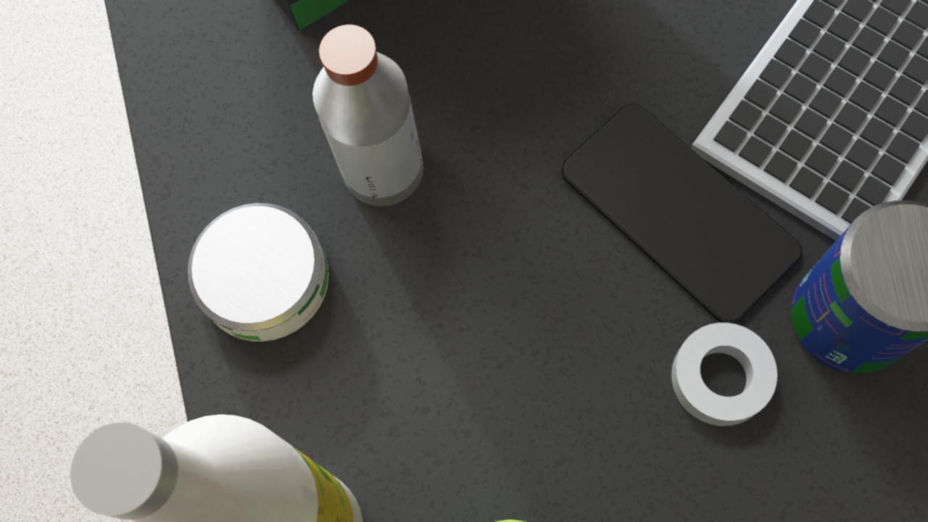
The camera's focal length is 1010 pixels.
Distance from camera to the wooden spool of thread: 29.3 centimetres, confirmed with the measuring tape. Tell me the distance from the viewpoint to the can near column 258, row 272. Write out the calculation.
Real span: about 8.8 cm
Opposite edges: (210, 222), (308, 320)
Span in pixels = sqrt((308 - 210)^2 + (320 - 222)^2) = 139 px
Distance from the camera = focal length * real span / span in pixels = 1010 * 8.8 / 139 = 63.9 cm
